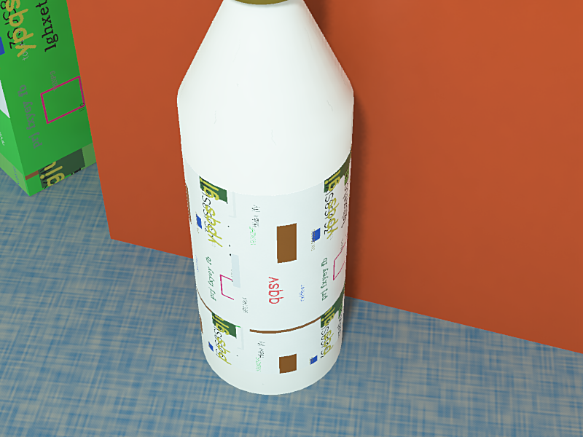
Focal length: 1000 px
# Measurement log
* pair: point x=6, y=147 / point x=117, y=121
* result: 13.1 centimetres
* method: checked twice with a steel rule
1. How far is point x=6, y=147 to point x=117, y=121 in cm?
13.1 centimetres
